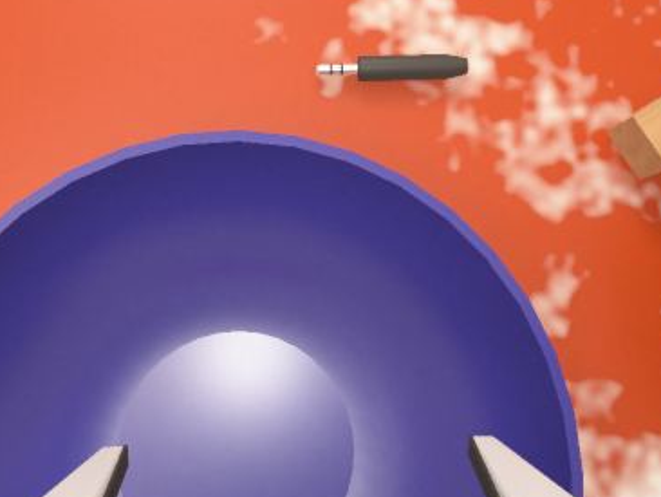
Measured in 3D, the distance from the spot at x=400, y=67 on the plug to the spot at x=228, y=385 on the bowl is 11.4 centimetres.
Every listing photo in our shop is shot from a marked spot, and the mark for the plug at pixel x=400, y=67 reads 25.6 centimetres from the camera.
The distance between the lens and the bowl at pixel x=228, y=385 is 24.6 centimetres.
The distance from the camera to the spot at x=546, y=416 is 21.7 centimetres.
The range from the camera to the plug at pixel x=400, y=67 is 25.6 centimetres.
